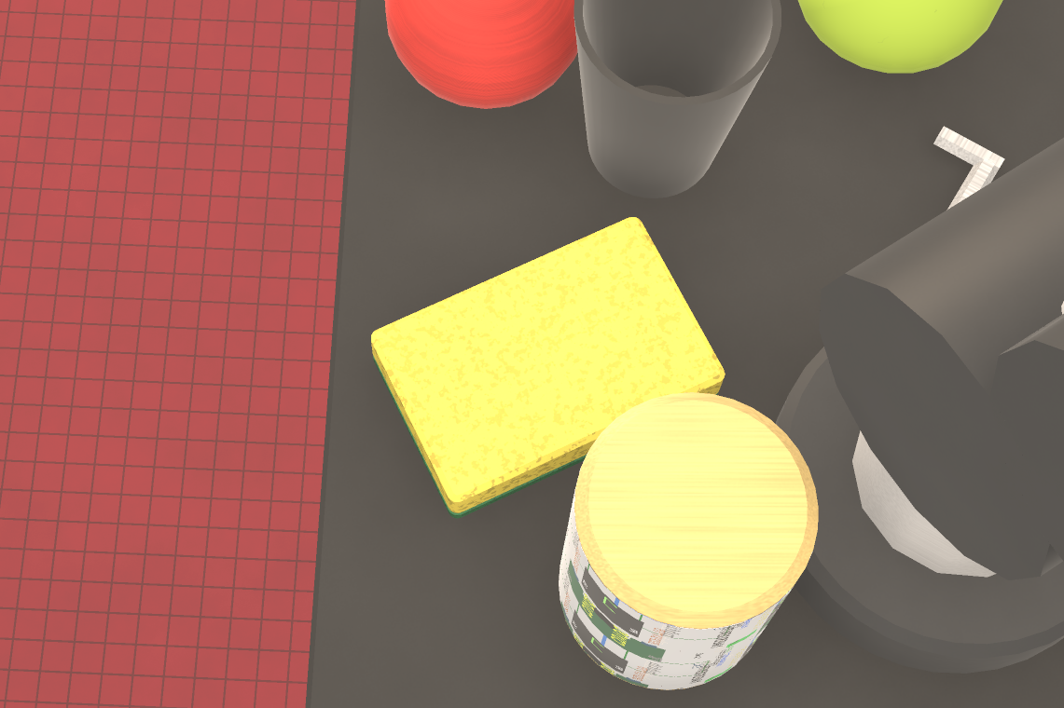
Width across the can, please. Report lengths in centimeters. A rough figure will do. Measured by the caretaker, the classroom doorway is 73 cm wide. 7 cm
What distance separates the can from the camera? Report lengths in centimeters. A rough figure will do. 59 cm
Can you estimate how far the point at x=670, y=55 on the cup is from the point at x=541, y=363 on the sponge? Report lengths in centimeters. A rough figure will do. 13 cm
